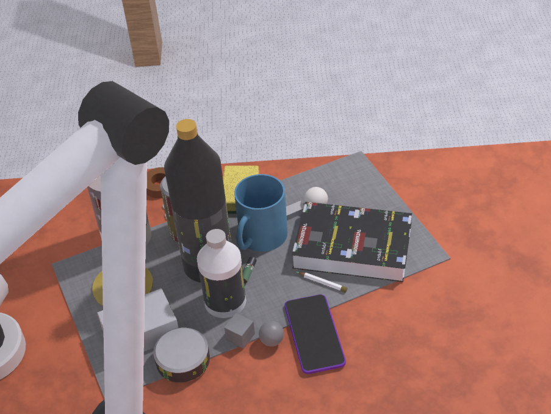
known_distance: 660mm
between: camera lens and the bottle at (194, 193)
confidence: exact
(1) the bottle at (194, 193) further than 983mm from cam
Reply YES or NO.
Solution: NO
